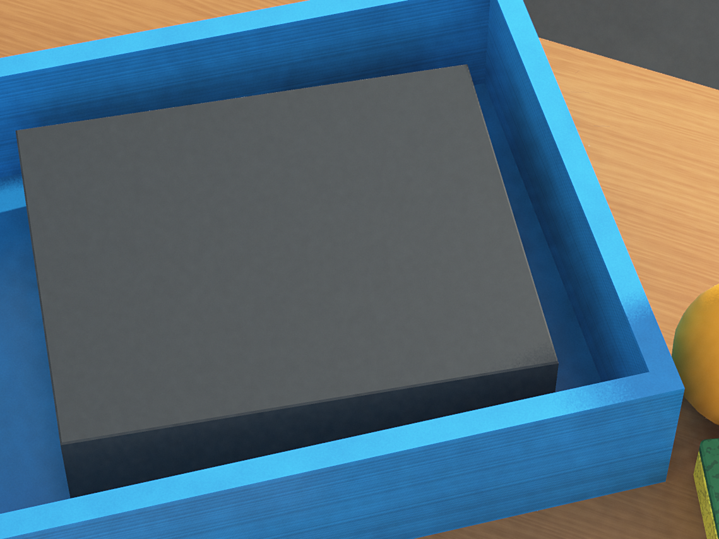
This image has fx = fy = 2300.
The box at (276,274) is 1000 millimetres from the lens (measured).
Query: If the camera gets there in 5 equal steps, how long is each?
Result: 200 millimetres
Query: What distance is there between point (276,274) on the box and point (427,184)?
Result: 84 millimetres
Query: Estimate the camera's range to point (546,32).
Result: 2370 millimetres
